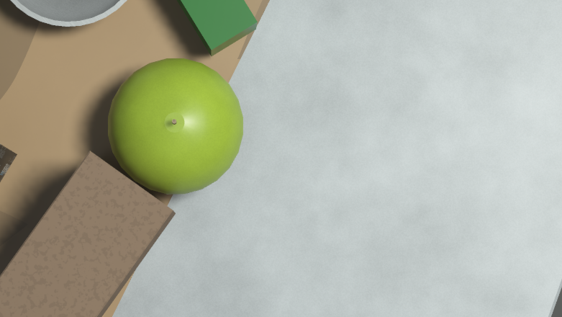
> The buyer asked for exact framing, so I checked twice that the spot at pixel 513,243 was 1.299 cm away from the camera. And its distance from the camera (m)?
1.299 cm can't be right. It looks like about 1.299 m.
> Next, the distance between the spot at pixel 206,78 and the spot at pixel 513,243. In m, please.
approximately 0.219 m
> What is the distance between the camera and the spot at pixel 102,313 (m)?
approximately 1.249 m
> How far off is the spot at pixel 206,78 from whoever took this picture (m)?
approximately 1.235 m
